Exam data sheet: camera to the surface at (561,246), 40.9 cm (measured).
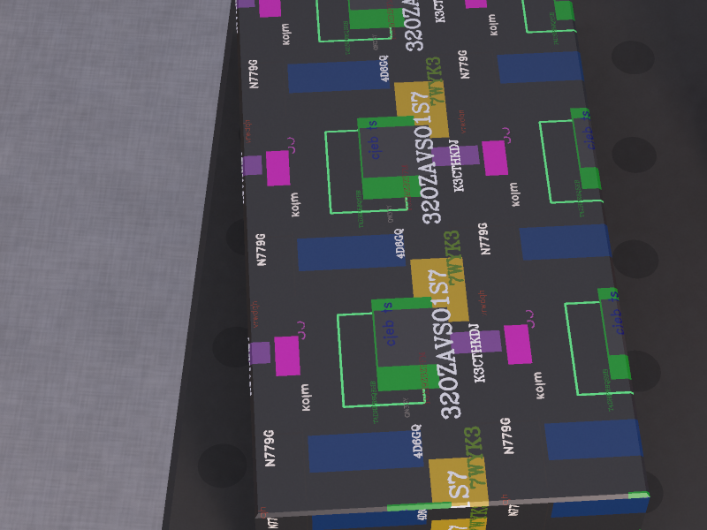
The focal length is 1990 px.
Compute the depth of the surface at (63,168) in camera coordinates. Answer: 128.3 cm.
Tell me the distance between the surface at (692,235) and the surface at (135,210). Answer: 84.2 cm.
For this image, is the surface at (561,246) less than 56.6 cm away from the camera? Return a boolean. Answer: True
